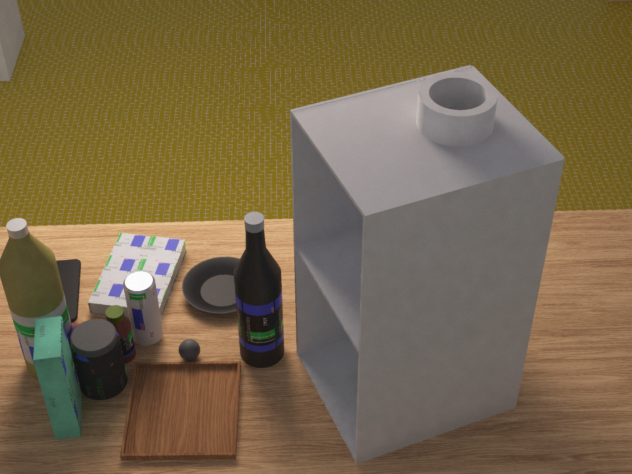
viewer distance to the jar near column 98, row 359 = 1.6 meters.
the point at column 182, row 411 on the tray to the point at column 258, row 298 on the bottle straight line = 0.2 meters.
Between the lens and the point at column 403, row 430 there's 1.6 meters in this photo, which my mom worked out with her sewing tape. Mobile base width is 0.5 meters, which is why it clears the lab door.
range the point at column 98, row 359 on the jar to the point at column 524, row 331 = 0.7 meters.
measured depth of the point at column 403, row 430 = 1.6 meters.
